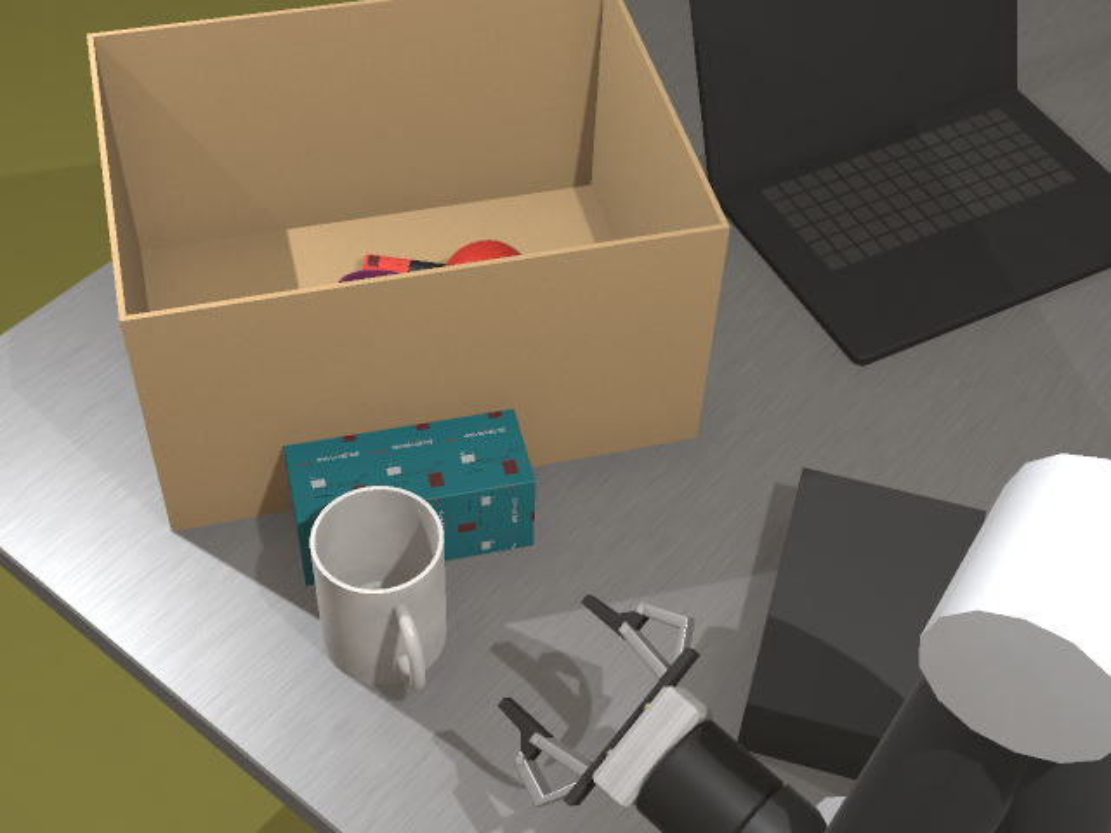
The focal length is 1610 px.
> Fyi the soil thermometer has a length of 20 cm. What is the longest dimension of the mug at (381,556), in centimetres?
13.5
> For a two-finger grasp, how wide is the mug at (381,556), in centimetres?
8.3
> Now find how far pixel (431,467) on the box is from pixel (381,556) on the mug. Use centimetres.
7.1
